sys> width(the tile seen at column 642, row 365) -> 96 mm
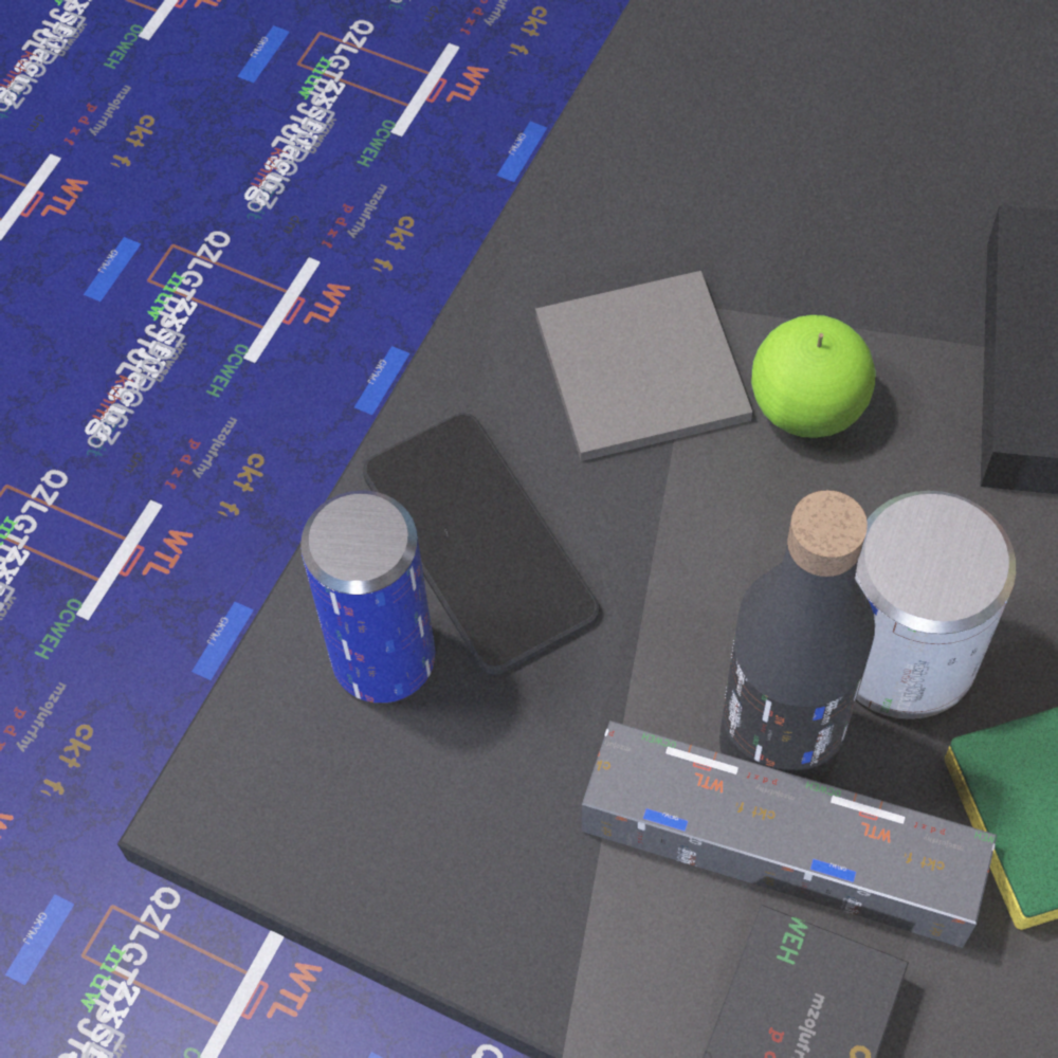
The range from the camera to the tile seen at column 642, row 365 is 1101 mm.
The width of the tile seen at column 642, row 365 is 96 mm.
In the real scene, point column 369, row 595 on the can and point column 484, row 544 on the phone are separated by 154 mm, point to point.
